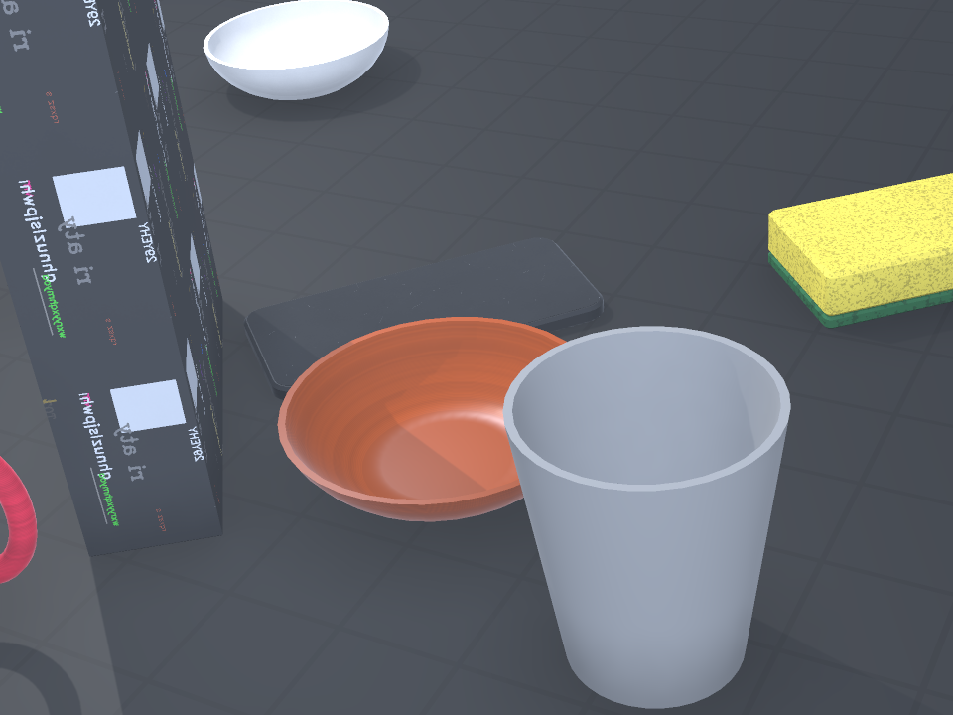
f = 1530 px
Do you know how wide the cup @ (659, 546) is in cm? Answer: 7.8
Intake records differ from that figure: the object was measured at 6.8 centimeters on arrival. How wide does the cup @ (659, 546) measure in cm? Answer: 6.8
